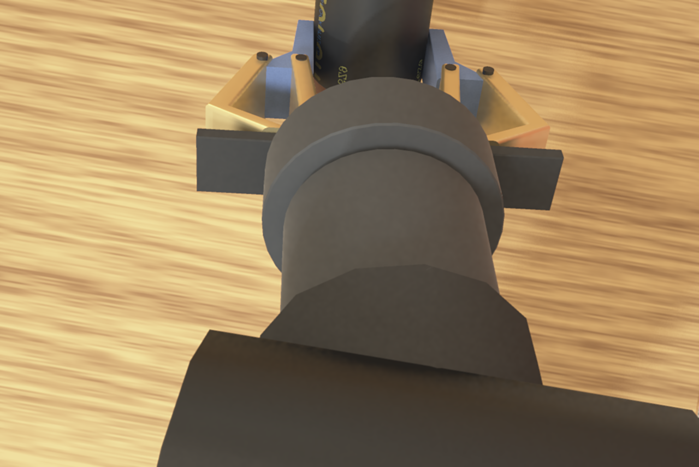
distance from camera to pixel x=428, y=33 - 0.422 meters
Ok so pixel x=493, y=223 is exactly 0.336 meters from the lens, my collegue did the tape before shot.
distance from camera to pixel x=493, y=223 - 0.336 meters
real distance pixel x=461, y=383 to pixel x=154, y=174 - 0.408 meters
